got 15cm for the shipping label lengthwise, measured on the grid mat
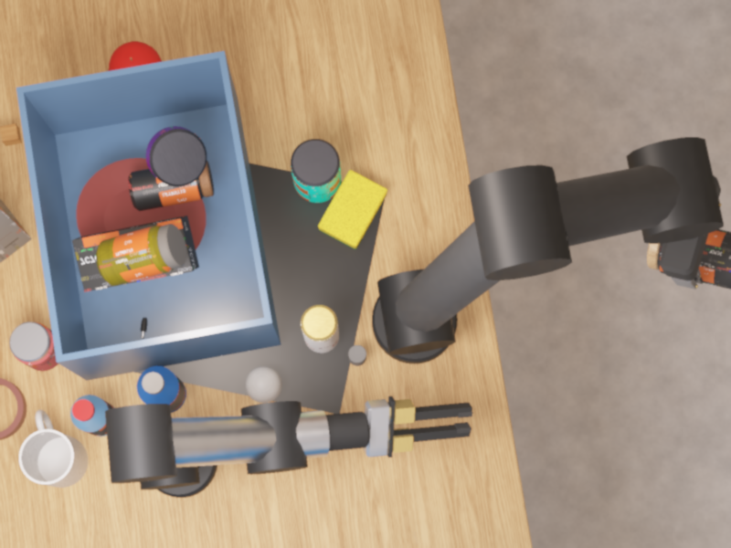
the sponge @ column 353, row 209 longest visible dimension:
10cm.
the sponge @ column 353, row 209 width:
7cm.
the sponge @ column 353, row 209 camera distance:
225cm.
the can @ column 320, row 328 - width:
5cm.
